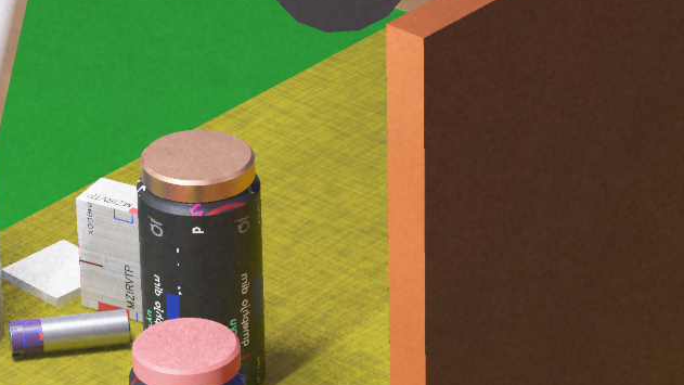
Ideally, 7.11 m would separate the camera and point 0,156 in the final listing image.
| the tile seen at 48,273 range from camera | 2.51 m |
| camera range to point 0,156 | 4.04 m |
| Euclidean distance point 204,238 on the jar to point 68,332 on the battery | 0.15 m |
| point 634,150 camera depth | 1.81 m |
